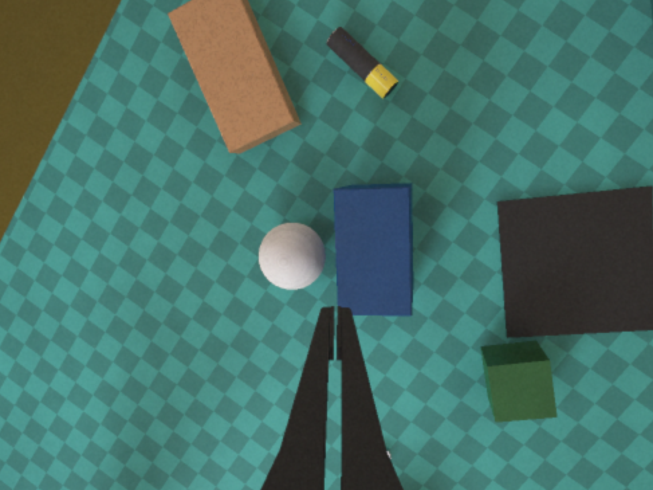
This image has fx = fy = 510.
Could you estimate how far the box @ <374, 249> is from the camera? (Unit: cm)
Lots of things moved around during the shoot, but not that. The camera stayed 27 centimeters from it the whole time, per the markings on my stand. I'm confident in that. 27 cm.
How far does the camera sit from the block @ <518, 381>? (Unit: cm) 30.5 cm.
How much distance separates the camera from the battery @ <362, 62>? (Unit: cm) 31.5 cm.
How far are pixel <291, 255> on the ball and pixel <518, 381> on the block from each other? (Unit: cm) 15.7 cm.
